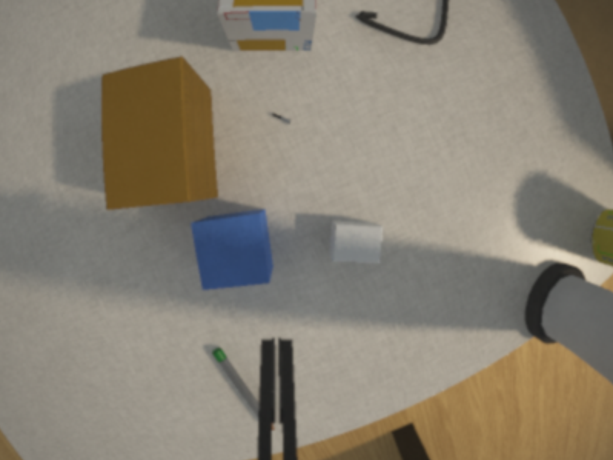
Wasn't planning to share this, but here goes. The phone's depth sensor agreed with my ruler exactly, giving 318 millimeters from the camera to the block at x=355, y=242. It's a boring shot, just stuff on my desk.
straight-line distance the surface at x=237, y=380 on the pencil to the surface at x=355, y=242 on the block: 209 millimeters.
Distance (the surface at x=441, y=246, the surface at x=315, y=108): 205 millimeters.
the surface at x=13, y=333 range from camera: 346 millimeters.
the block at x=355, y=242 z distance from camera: 318 millimeters.
